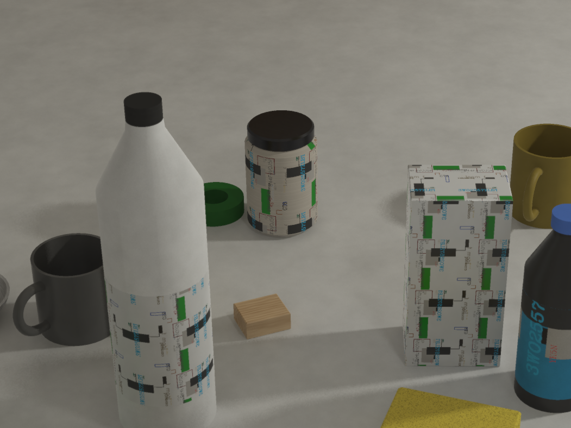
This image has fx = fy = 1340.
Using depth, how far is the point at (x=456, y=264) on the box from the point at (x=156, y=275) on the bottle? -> 28.2 cm
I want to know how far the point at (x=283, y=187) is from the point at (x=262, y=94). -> 36.9 cm
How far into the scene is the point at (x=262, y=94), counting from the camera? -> 176.3 cm
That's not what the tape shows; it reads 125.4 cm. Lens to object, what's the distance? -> 125.4 cm
